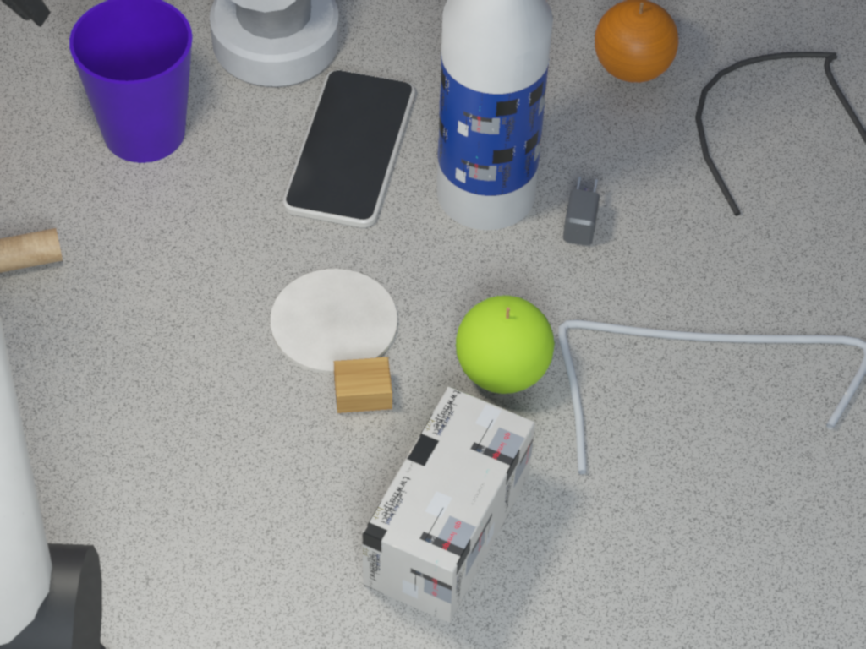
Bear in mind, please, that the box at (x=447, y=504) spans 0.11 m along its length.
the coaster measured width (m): 0.07
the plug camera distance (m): 1.12
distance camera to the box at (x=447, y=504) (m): 0.96
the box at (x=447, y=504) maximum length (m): 0.11
